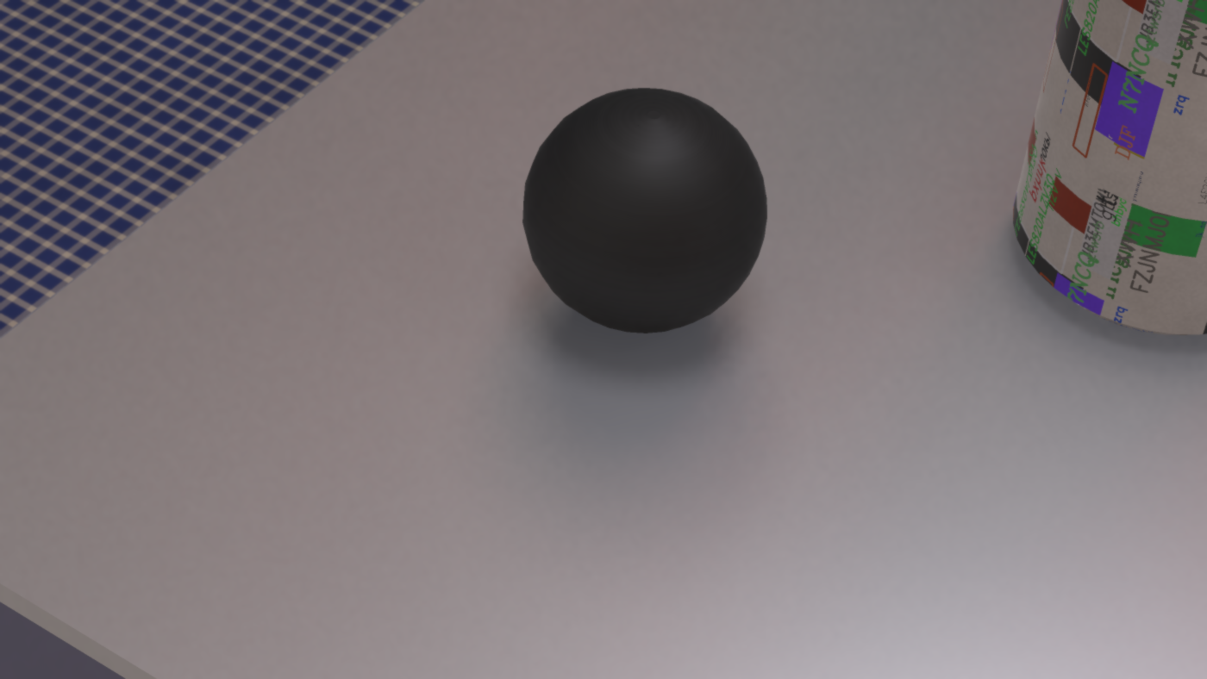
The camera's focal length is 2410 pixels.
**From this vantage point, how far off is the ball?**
approx. 17.6 inches

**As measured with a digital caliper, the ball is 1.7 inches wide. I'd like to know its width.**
1.7 inches

